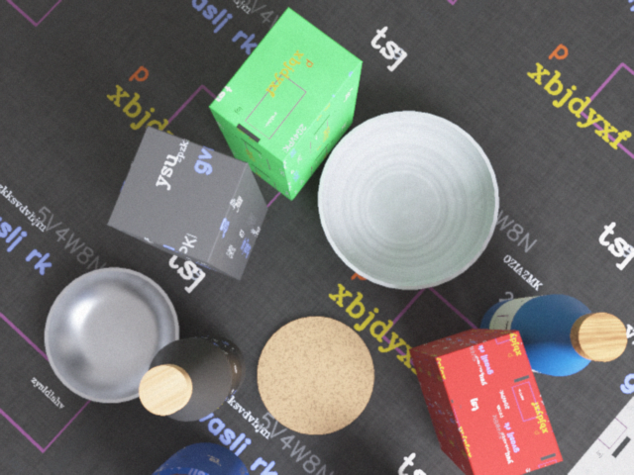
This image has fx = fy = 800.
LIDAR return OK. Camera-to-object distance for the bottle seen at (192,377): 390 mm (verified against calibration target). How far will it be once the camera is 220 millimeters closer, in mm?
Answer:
170 millimeters
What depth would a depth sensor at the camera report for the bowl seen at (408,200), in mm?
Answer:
550 millimeters
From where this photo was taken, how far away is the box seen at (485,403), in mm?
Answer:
414 millimeters
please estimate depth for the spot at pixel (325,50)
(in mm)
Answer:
426 millimeters
